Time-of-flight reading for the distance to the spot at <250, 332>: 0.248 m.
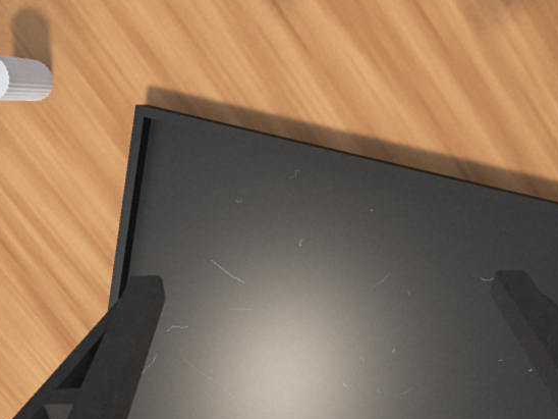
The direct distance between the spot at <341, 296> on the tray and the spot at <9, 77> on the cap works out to 0.188 m.
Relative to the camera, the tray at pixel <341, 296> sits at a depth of 0.236 m.
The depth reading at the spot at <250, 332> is 0.248 m.
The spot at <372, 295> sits 0.234 m from the camera.
